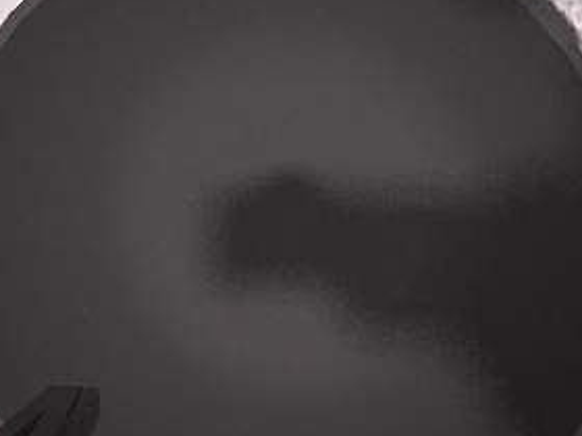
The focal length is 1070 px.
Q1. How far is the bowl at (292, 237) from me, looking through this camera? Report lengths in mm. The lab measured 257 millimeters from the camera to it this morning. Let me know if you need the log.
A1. 257 millimeters.

